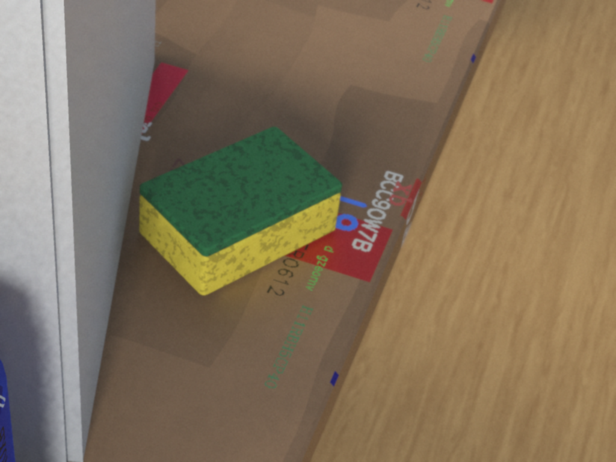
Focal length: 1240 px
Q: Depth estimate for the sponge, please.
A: 61.2 cm.
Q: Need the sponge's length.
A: 9.5 cm.
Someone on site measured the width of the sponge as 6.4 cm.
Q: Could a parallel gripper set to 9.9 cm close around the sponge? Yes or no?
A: Yes.
